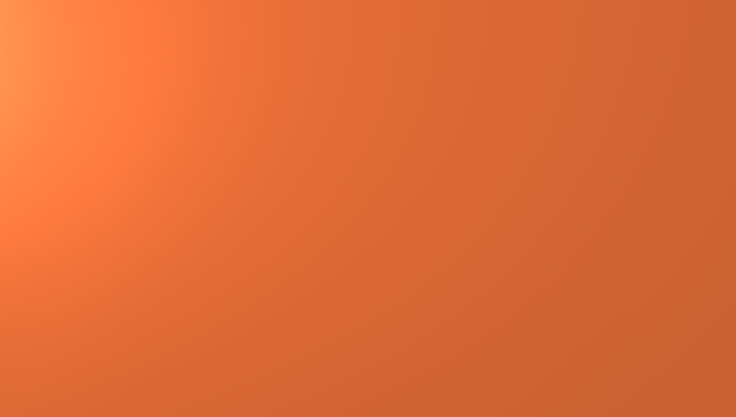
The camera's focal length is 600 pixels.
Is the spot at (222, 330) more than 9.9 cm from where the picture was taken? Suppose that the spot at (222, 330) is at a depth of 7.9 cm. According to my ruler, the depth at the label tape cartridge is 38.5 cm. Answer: no
